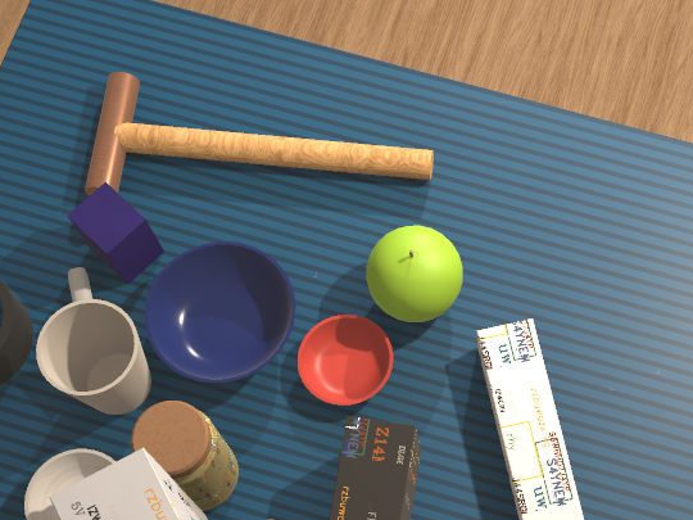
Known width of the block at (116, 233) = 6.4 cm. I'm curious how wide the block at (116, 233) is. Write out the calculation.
Actual span ≈ 6.4 cm (given)
There's nothing to calculate: the width is 6.4 cm.
